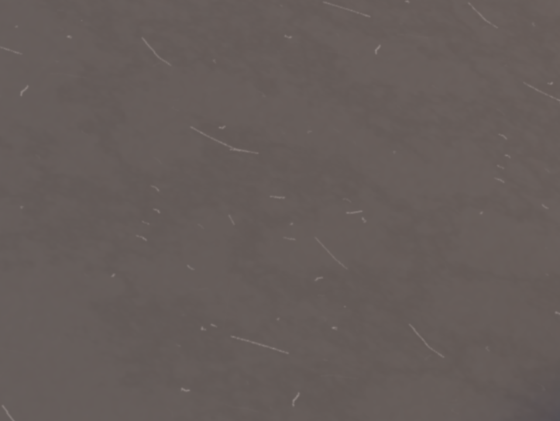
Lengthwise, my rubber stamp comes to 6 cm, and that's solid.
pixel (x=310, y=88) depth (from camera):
144 cm
